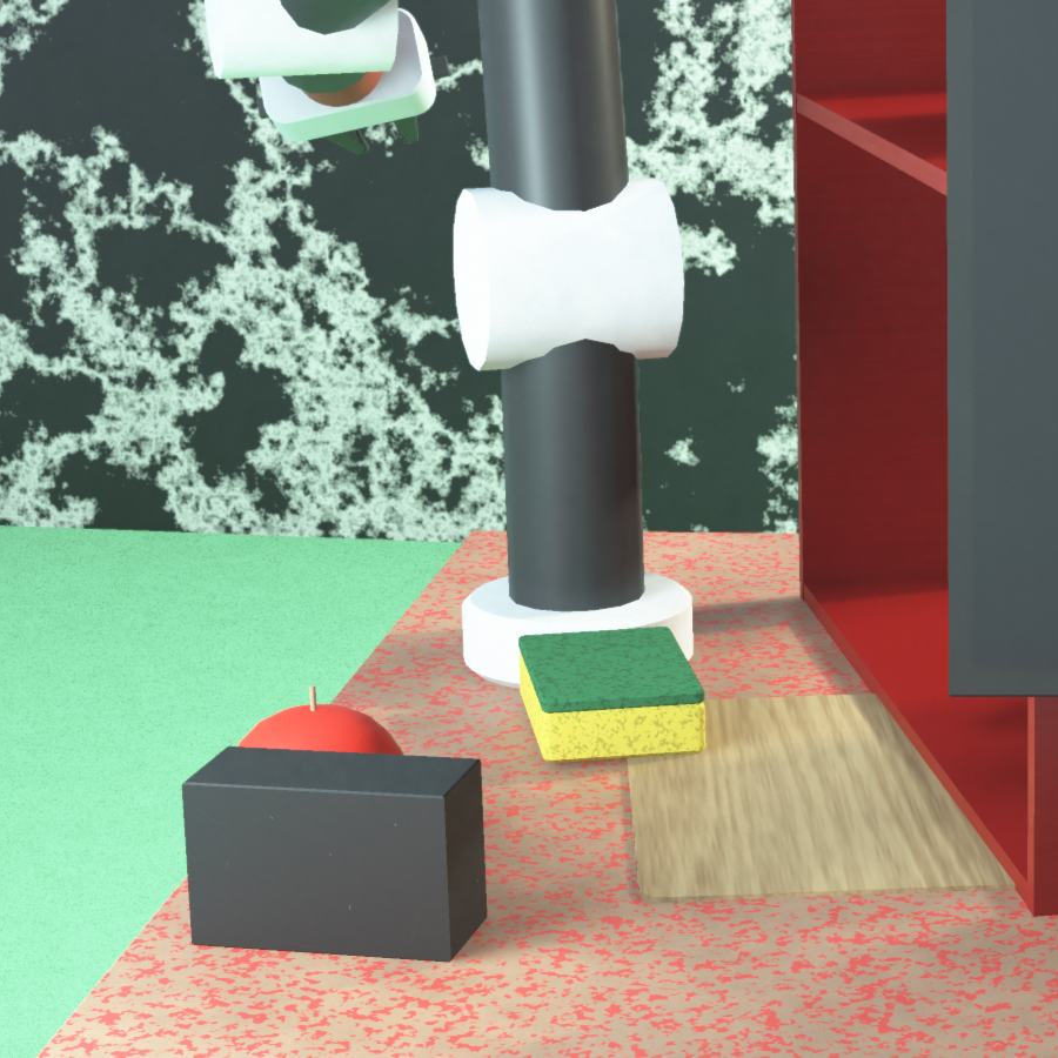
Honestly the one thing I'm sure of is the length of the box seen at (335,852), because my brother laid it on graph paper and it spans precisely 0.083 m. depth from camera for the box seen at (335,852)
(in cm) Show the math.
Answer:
Real size ≈ 8.3 cm (as stated)
Edges: (186, 846), (484, 861)
Size in pixels = √((484 − 186)² + (861 − 846)²) = 298 px
Focal length ≈ 3150 px
Depth = focal length × real size ÷ size in pixels = 3150 × 8.3 ÷ 298 = 87.7 cm
